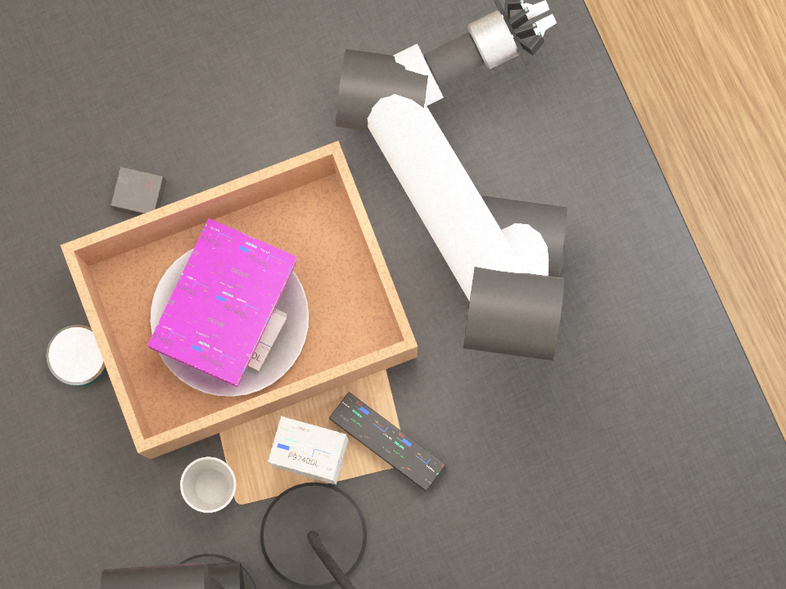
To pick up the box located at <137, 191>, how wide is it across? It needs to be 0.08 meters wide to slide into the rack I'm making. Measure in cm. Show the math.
Distance ~ 357.3 cm
Edges: (114, 187), (161, 198)
Apparent size = sqrt((161 - 114)**2 + (198 - 187)**2) = 48 px
Focal length ~ 2550 px
True size = distance * apparent size / focal length = 357.3 * 48 / 2550 = 6.7 cm
